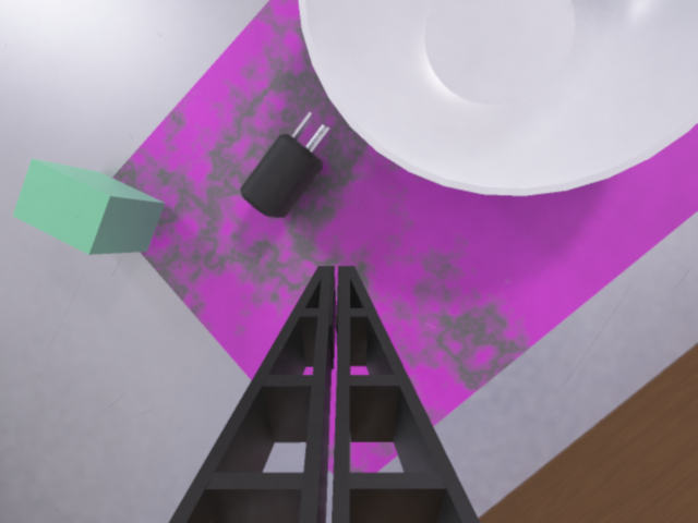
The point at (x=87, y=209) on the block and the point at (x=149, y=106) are 8 cm apart.
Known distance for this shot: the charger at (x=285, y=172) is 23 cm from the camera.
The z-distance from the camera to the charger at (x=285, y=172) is 23 cm.
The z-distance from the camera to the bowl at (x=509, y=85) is 24 cm.
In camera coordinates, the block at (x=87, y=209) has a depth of 24 cm.
